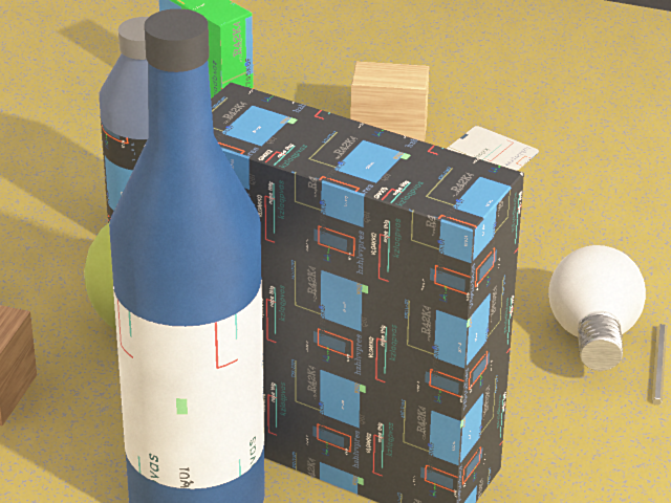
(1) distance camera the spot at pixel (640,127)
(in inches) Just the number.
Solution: 55.8
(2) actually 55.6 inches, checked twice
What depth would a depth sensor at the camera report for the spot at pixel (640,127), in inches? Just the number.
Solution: 55.6
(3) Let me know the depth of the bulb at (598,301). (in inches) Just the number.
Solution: 46.2
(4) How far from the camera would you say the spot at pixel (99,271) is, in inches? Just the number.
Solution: 46.3
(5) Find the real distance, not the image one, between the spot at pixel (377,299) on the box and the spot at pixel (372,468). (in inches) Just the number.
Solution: 4.6
